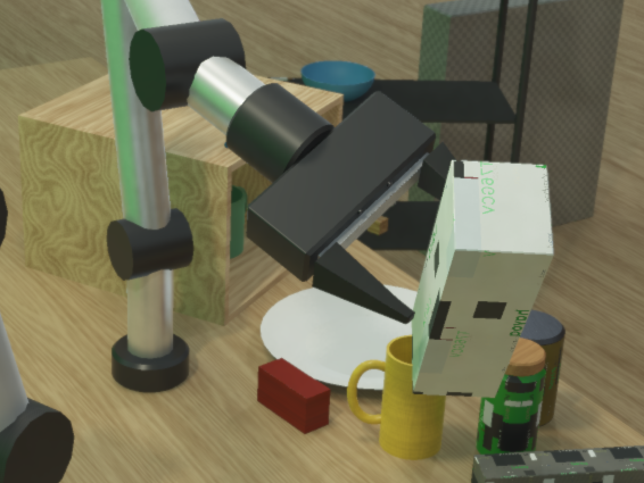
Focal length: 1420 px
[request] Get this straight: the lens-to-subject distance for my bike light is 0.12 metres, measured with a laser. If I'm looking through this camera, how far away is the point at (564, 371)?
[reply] 3.14 metres.
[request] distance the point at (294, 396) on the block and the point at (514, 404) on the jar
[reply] 0.23 metres.
